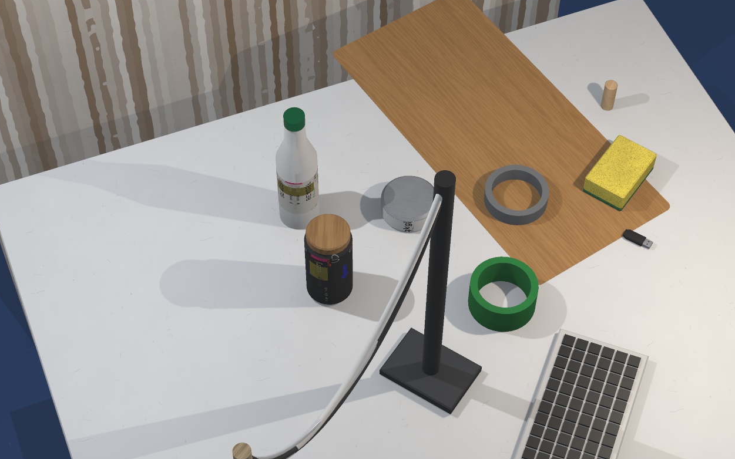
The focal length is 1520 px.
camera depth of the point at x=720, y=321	2.18 metres.
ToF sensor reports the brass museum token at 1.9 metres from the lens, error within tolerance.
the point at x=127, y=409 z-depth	2.09 metres.
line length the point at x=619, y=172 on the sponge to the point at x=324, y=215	0.48 metres.
